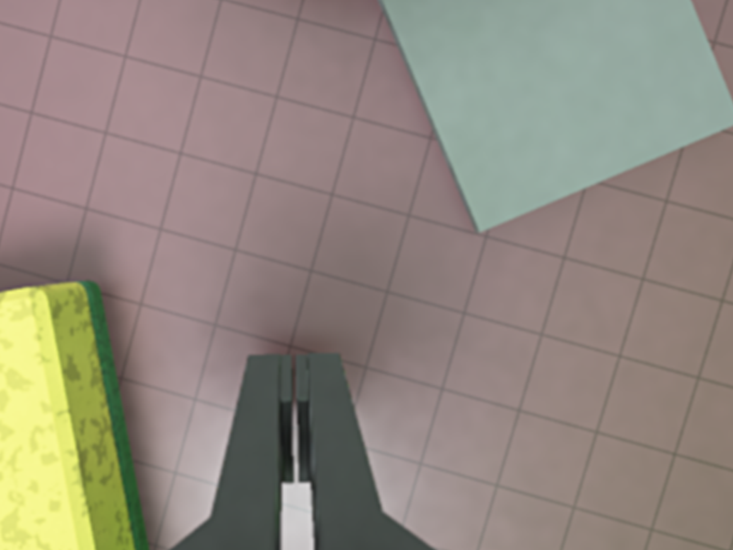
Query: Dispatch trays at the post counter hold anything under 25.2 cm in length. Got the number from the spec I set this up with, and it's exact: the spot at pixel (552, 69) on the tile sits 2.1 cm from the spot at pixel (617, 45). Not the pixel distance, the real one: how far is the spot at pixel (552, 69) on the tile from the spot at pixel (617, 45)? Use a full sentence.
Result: The 3D distance between the spot at pixel (552, 69) on the tile and the spot at pixel (617, 45) comes to 2.1 cm.
